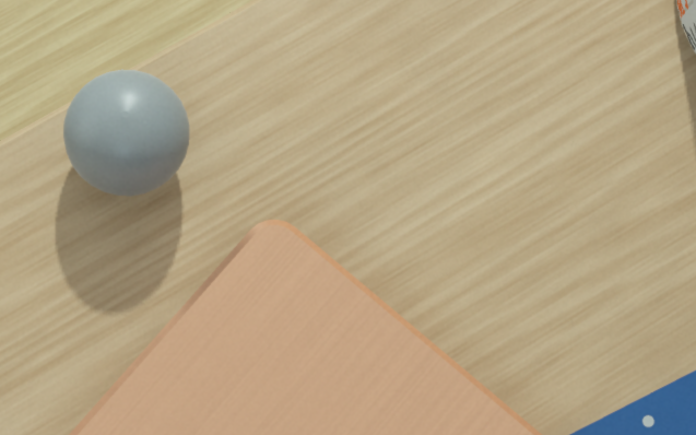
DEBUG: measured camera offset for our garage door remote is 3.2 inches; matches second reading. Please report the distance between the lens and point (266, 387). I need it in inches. 17.9 inches.
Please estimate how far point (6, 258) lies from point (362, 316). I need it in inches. 4 inches.
